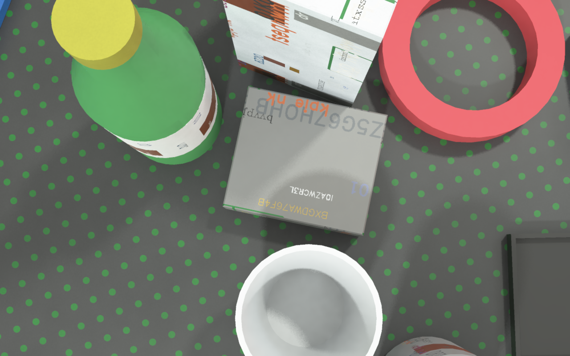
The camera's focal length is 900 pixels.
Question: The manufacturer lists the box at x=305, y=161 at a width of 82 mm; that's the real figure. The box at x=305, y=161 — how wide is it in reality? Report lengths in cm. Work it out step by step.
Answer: Physical size ≈ 8.2 cm (as stated)
There's nothing to calculate: the width is 8.2 cm.
